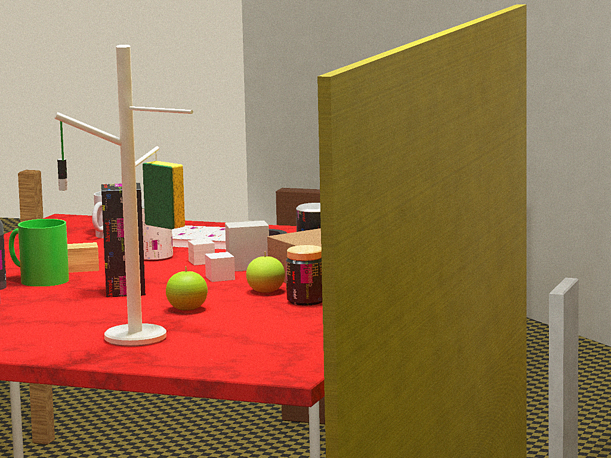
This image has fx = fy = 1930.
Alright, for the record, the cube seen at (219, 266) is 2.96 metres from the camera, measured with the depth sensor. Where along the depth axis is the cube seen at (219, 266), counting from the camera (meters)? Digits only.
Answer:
2.96
